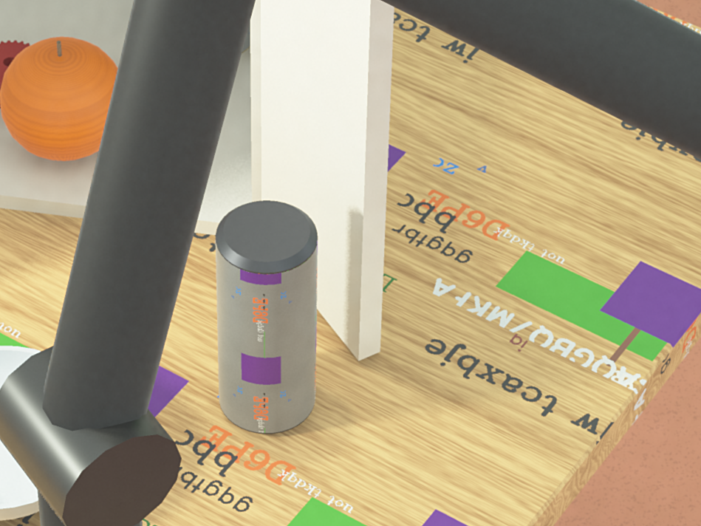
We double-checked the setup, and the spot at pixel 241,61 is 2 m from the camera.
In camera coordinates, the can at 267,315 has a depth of 1.68 m.
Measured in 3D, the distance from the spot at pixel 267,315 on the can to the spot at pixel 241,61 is 0.37 m.
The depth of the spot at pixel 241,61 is 2 m.
